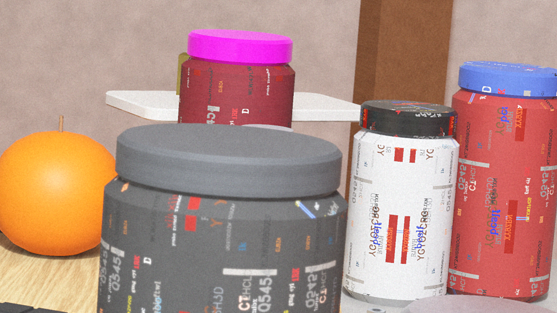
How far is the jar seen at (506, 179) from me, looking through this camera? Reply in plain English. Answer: Along the camera's viewing axis, the jar seen at (506, 179) is 100.3 centimetres out.
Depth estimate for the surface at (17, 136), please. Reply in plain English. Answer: The depth of the surface at (17, 136) is 369.8 centimetres.
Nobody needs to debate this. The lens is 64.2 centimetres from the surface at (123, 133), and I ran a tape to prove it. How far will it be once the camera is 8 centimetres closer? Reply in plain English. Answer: It works out to 56.2 centimetres.
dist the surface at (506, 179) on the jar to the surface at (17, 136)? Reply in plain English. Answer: The direct distance between the surface at (506, 179) on the jar and the surface at (17, 136) works out to 292.5 centimetres.
